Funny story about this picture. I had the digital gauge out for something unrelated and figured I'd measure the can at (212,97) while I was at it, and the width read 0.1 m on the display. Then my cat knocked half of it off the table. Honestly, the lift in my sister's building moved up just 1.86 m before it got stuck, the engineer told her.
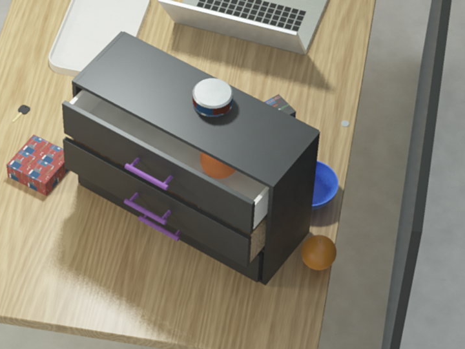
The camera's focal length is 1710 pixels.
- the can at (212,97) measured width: 0.1 m
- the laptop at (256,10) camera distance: 5.06 m
